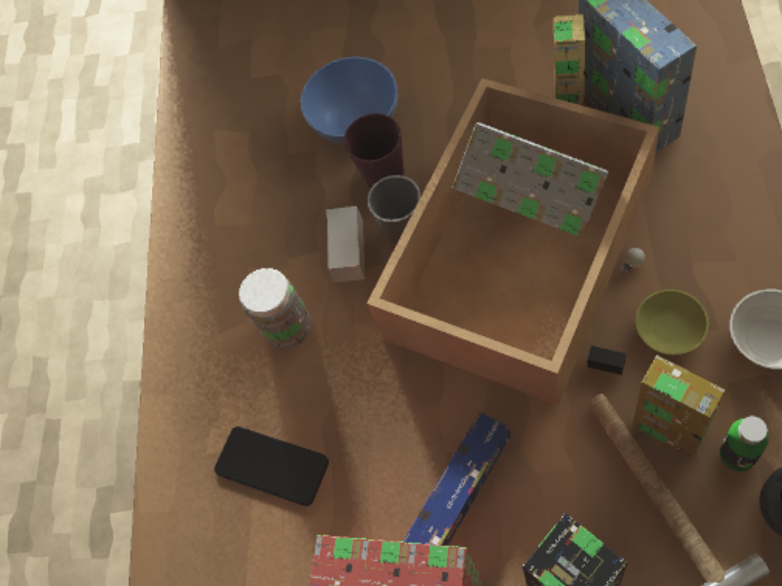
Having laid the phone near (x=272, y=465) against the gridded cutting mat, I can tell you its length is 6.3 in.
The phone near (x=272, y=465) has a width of 3 in.
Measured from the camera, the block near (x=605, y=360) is 54.7 in away.
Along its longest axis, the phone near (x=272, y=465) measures 6.3 in.
